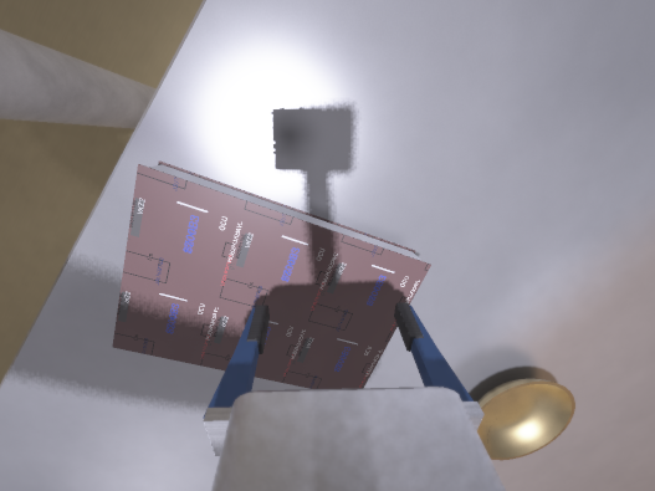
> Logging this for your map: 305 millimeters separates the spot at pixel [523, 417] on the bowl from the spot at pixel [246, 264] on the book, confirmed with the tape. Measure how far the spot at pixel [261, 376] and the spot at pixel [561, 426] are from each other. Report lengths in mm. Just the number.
280
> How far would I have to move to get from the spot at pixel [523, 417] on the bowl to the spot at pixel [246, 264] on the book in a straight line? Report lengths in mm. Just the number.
305
